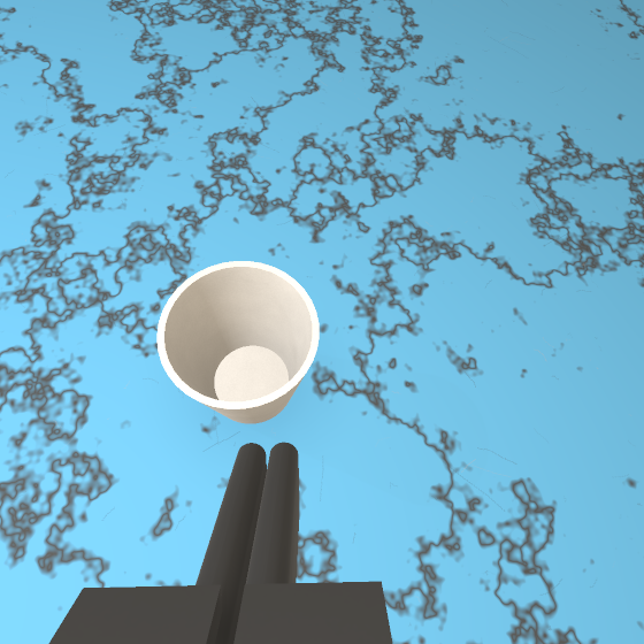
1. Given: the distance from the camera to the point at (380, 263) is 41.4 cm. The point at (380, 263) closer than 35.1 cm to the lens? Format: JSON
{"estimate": false}
